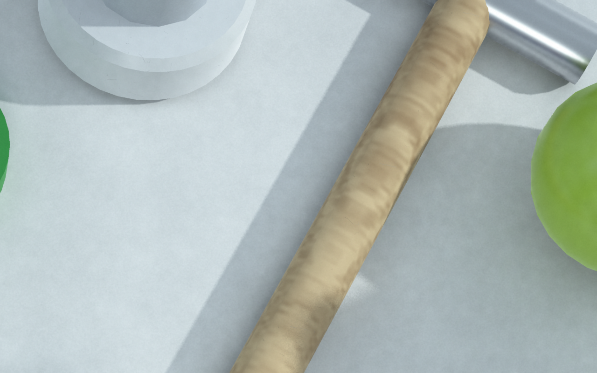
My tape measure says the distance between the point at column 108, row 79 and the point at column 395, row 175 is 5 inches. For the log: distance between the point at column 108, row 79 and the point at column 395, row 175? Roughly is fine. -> 5 inches
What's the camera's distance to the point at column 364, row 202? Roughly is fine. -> 36 inches
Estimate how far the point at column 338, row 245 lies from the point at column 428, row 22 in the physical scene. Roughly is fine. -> 5 inches
